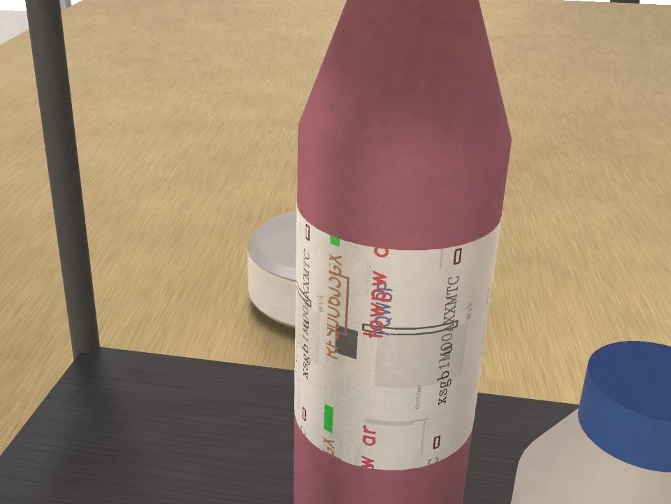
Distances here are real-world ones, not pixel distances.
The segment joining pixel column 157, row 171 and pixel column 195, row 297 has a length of 18.8 cm.
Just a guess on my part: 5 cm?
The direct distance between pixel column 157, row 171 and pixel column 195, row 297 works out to 18.8 cm.
